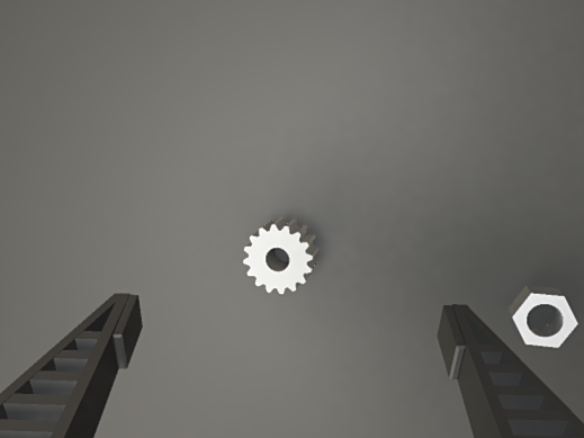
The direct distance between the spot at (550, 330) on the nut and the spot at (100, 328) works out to 0.161 m.
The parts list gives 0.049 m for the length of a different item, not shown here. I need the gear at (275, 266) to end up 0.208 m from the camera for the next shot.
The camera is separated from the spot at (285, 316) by 0.235 m.
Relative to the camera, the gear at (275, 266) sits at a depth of 0.222 m.
